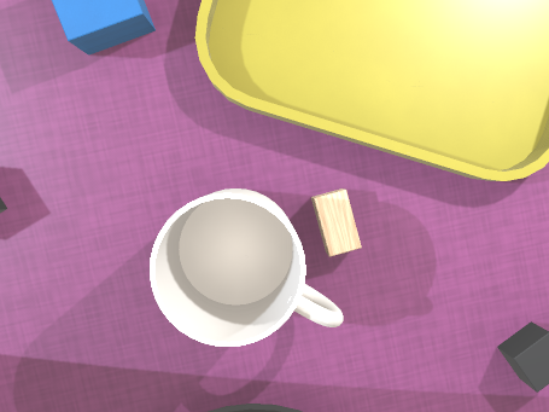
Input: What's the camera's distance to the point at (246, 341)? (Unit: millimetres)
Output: I'd say 362 mm.
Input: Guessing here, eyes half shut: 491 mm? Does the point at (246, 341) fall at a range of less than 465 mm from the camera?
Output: yes
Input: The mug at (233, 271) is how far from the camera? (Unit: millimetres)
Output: Somewhere near 462 mm.
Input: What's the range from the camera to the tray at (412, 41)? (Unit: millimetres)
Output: The camera is 457 mm from the tray at (412, 41).
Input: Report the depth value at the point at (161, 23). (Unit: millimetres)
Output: That's 456 mm.
